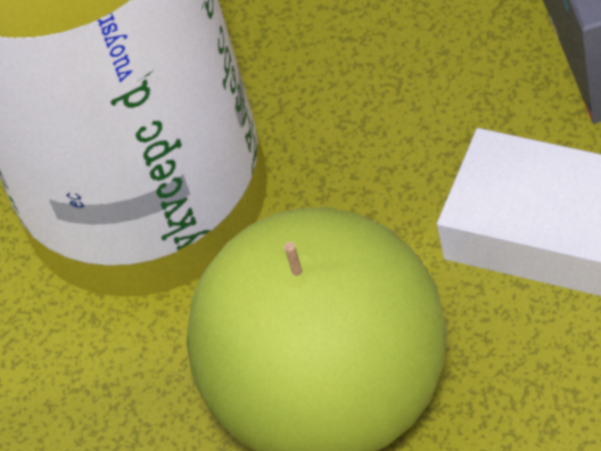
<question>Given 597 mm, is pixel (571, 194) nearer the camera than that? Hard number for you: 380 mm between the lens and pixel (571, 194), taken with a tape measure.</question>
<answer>yes</answer>
